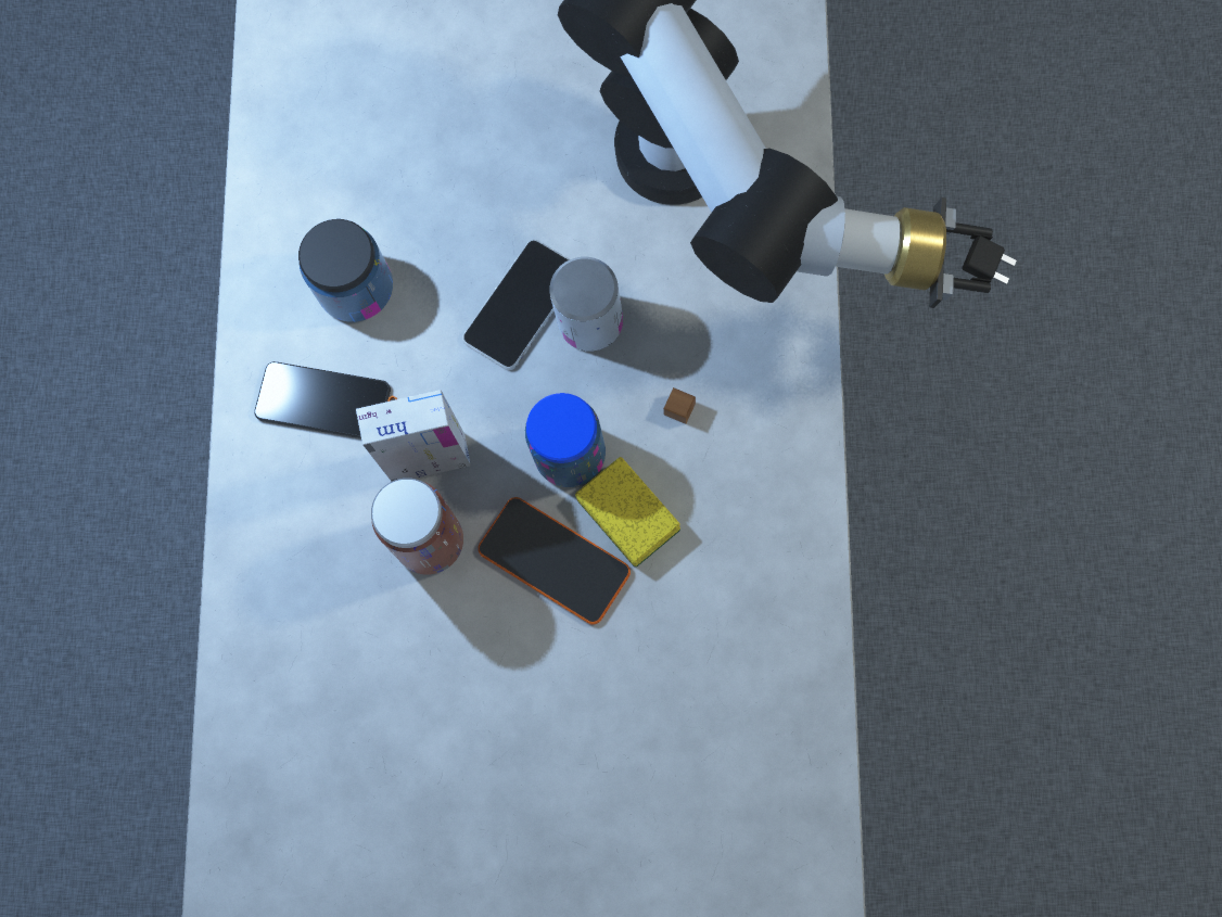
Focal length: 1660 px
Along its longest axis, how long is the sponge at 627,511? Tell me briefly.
It measures roughly 0.3 feet.
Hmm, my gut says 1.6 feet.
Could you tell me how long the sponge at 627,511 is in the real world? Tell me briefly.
Probably 0.3 feet.
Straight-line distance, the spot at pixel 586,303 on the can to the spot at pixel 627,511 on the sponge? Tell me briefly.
About 0.8 feet apart.
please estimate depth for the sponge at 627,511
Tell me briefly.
Around 5.9 feet.
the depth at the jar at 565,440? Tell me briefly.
Its depth is about 5.7 feet.
